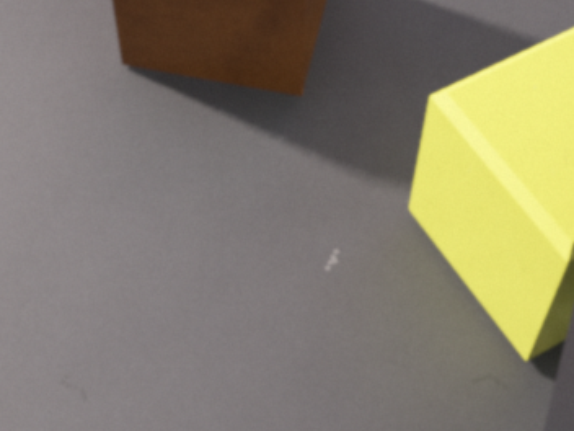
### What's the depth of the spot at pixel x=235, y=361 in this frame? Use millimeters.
165 millimeters, roughly.

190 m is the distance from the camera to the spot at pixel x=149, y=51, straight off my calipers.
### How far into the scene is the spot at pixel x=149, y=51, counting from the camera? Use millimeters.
190 m can't be right. It looks like about 189 millimeters.

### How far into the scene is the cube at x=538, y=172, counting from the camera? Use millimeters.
It's roughly 147 millimeters from the lens.

